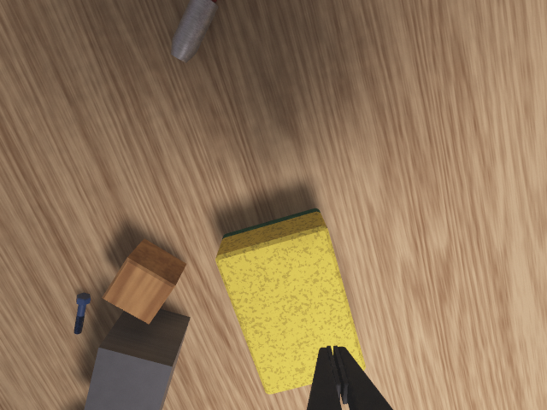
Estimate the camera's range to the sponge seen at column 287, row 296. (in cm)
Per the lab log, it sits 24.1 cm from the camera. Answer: 24.1 cm
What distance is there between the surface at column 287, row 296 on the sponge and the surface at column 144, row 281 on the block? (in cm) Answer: 9.6 cm
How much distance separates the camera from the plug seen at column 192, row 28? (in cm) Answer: 21.8 cm
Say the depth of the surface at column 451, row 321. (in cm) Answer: 29.6 cm
